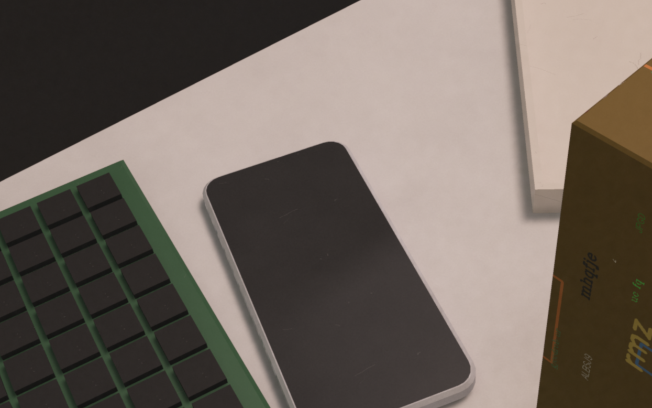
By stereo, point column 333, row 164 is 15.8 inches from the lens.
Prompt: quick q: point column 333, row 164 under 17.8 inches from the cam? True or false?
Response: true

